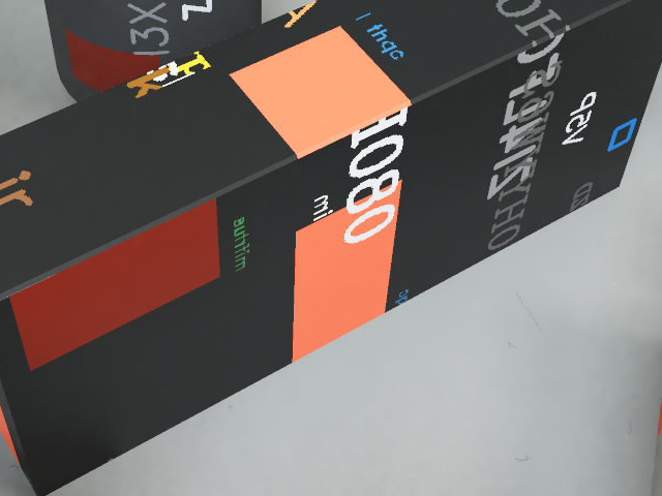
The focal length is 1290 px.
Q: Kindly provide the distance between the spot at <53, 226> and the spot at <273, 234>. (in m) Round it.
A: Roughly 0.05 meters
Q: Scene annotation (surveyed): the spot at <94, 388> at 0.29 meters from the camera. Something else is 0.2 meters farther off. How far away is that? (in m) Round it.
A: 0.49 meters
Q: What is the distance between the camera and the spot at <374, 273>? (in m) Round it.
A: Roughly 0.33 meters
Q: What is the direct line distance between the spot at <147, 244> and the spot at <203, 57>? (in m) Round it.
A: Roughly 0.05 meters
